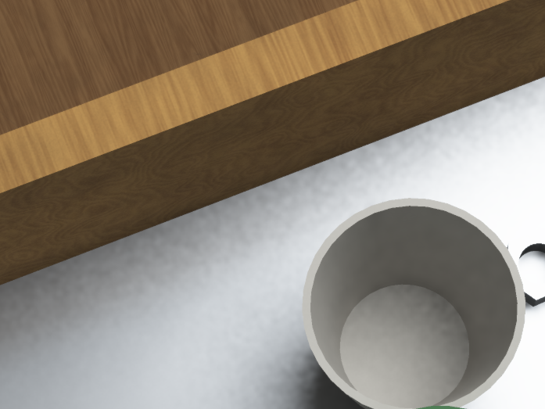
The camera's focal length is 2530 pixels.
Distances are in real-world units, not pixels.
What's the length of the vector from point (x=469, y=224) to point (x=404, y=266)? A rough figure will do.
Approx. 0.06 m.
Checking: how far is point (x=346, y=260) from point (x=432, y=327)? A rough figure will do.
Approx. 0.06 m.
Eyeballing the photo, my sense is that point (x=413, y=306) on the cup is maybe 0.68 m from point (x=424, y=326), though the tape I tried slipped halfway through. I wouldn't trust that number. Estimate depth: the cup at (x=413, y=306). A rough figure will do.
Approx. 1.01 m.
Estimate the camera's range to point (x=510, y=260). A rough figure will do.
Approx. 0.93 m.
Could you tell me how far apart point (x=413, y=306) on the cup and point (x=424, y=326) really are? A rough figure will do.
Approx. 0.01 m.
